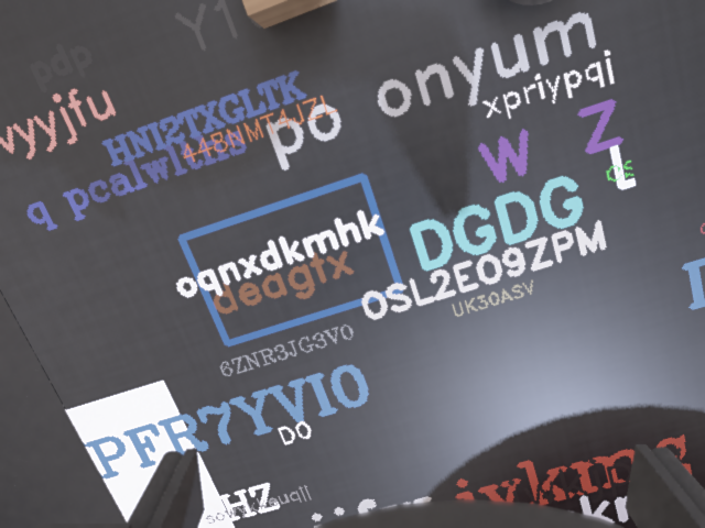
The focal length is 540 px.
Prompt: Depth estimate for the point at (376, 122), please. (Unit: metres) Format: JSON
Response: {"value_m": 0.15}

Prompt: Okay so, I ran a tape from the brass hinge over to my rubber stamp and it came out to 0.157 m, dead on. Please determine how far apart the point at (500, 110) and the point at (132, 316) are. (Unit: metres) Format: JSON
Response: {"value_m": 0.126}

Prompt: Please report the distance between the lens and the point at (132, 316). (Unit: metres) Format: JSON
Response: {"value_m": 0.168}

